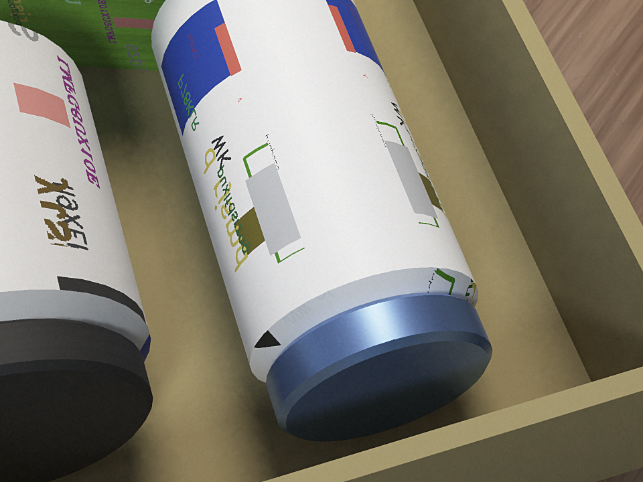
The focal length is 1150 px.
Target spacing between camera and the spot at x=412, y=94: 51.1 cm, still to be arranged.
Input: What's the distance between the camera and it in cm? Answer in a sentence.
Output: The camera is 41.7 cm from the spot at x=412, y=94.
